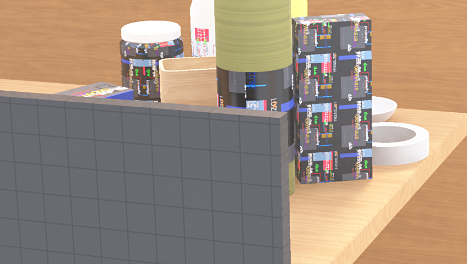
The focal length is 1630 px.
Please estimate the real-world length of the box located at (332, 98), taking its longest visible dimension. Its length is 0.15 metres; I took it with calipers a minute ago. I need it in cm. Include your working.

Real span = 15.0 cm (as stated)
So the length is 15.0 cm.
